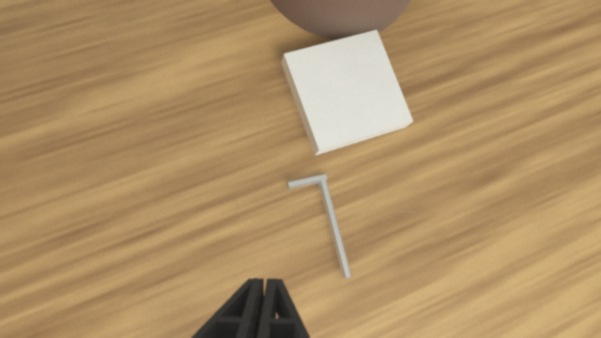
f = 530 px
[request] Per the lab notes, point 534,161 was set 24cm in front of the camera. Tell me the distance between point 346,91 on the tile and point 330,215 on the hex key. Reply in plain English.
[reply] Straight-line distance, point 346,91 on the tile to point 330,215 on the hex key: 5.2cm.
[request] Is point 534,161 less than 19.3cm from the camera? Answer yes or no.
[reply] no
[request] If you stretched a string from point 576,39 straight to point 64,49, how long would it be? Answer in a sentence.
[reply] The distance from point 576,39 to point 64,49 is 23.2cm.
